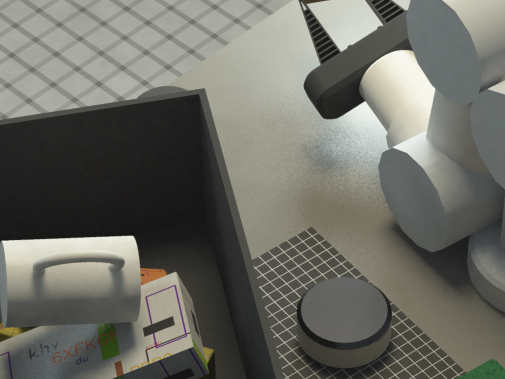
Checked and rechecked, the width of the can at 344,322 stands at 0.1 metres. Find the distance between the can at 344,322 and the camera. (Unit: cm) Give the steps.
Real size ≈ 10.0 cm (your figure)
Opposite edges: (296, 322), (391, 322)
Size in pixels = 391 - 296 = 95 px
Focal length ≈ 1960 px
Depth = focal length * real size / size in pixels = 1960 * 10.0 / 95 = 206.3 cm
